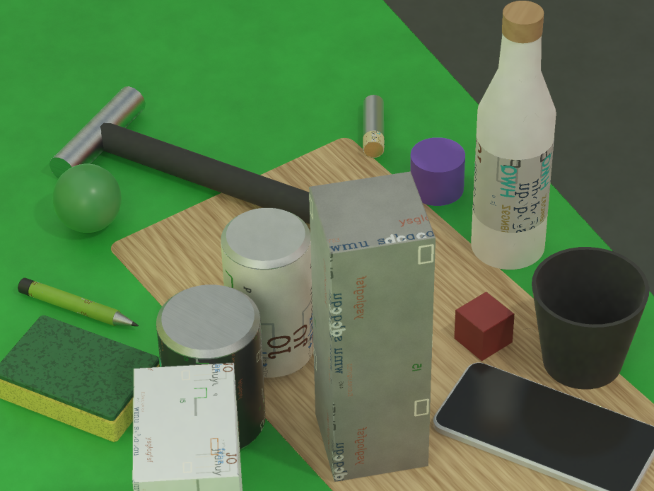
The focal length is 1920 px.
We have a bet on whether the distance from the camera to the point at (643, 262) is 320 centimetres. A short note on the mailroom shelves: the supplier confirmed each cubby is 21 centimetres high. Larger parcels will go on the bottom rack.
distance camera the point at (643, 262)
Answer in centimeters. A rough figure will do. about 254 centimetres
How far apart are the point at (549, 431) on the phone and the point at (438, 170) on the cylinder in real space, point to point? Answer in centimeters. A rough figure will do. about 27 centimetres
